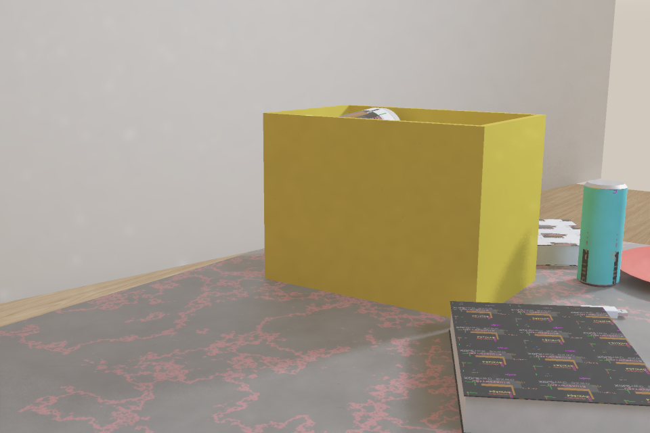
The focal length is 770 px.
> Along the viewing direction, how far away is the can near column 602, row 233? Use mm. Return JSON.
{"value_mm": 979}
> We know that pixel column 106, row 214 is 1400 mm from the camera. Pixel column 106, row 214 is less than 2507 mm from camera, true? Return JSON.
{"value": true}
